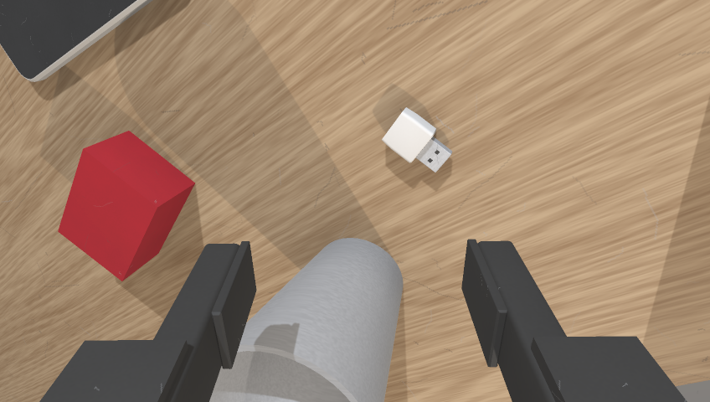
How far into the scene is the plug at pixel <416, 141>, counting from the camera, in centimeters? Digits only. 20.1
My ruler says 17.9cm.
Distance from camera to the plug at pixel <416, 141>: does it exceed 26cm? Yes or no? no
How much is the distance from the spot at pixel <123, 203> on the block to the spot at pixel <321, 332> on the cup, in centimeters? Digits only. 13.1
